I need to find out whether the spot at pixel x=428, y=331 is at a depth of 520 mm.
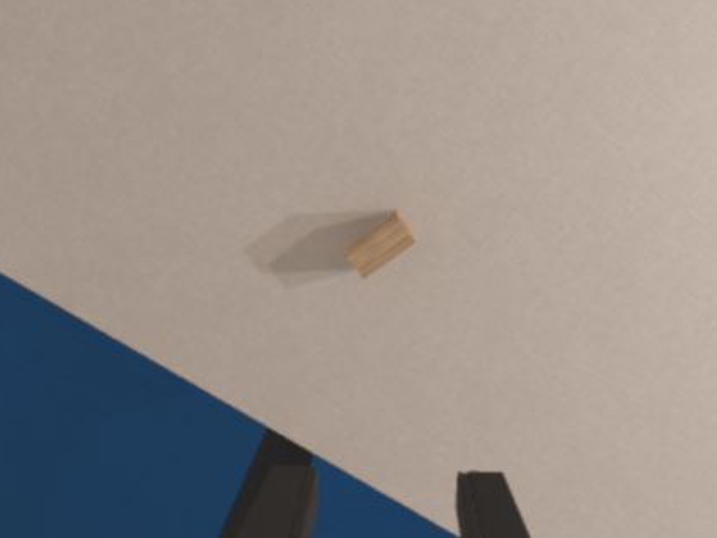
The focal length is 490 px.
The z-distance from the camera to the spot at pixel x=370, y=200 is 416 mm.
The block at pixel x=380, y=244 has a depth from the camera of 388 mm.
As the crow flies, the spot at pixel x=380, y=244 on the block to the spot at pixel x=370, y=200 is 49 mm.
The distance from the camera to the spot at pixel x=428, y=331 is 443 mm.
